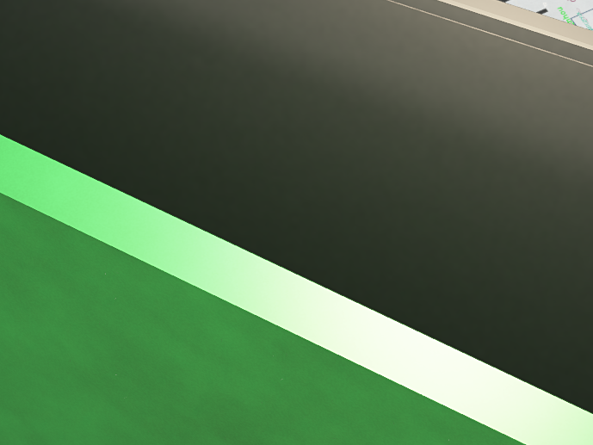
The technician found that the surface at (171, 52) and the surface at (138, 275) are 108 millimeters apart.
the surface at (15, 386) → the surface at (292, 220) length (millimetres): 100
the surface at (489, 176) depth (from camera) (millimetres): 688
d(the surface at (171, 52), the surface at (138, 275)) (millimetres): 108
